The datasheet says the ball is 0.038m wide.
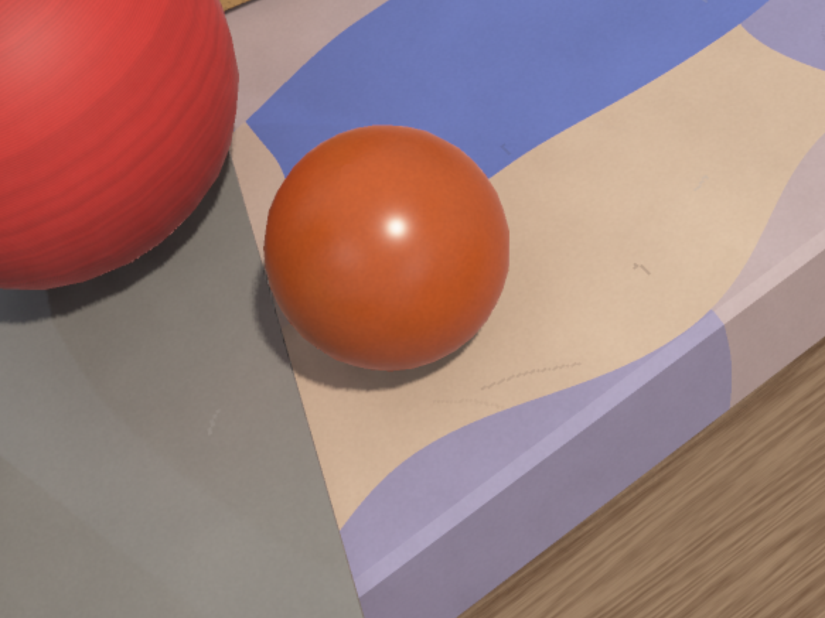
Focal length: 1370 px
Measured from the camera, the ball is 0.202m away.
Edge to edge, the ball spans 0.038m.
